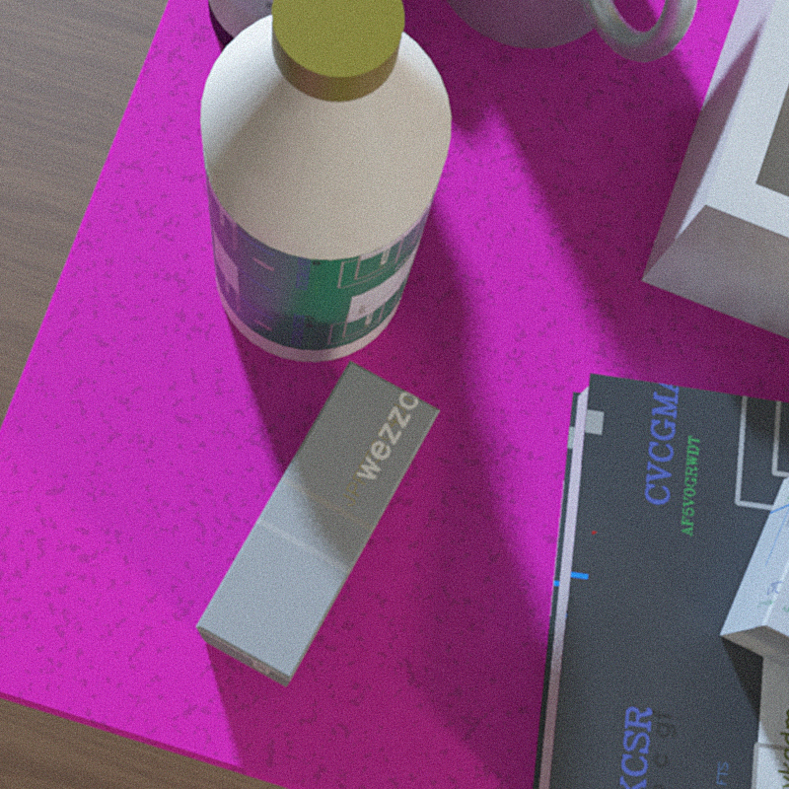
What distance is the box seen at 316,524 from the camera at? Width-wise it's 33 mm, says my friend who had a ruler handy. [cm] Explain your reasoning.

Real span ≈ 3.3 cm (from the question)
Edge pixels: (270, 497), (362, 548)
Span in pixels = √((362 − 270)² + (548 − 497)²) = 105 px
Focal length ≈ 1420 px
Distance from the camera = focal length × real span / span in pixels = 1420 × 3.3 / 105 = 44.6 cm
